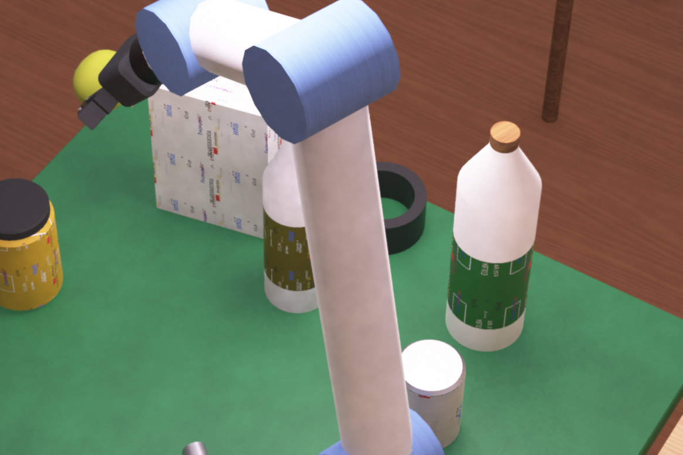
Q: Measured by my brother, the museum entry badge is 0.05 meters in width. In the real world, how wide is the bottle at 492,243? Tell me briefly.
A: Around 0.09 meters across.
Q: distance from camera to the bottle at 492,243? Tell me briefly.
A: That's 2.13 meters.
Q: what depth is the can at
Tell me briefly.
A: 2.11 meters from the camera.
